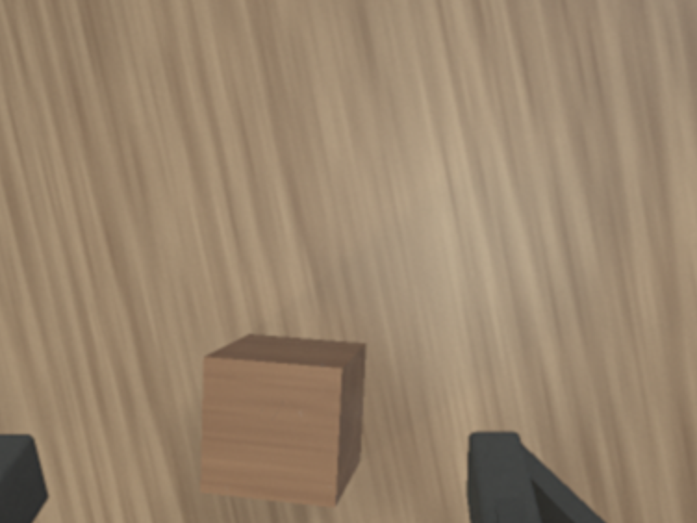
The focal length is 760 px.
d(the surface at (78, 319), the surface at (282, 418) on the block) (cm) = 7.8
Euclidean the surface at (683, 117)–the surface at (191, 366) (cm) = 14.3
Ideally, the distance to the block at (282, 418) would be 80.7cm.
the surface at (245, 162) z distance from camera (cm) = 20.4
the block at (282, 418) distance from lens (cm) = 17.3
